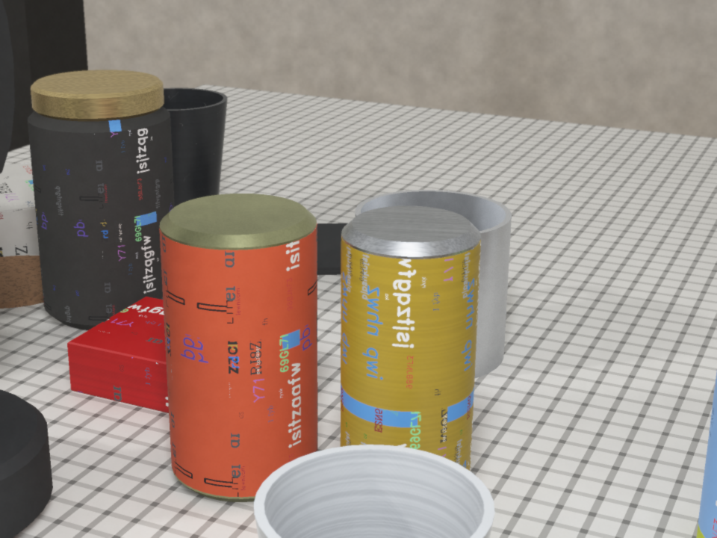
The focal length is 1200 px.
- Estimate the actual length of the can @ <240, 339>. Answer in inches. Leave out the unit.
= 5.2
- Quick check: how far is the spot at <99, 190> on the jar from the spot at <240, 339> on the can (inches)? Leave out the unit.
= 8.2
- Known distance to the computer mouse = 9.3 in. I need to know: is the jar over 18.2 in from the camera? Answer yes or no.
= yes
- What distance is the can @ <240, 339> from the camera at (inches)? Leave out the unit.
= 19.2
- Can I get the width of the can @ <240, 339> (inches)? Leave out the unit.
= 2.5
